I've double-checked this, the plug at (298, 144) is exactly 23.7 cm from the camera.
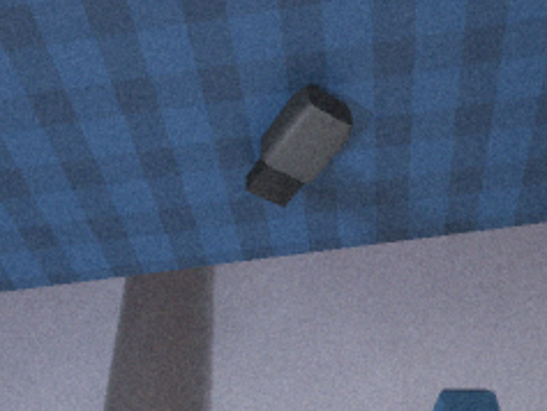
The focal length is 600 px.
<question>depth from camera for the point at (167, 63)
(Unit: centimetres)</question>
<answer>23.3 cm</answer>
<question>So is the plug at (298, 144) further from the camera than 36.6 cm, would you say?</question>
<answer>Nope</answer>
